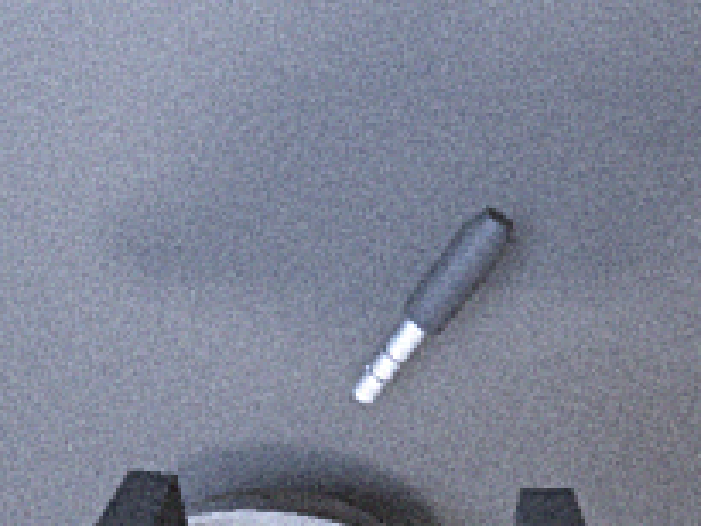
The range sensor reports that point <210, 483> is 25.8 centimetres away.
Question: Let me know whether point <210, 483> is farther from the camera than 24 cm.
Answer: Yes.

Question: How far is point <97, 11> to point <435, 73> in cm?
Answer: 8.6 cm.

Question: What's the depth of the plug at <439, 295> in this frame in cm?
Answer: 19.2 cm.

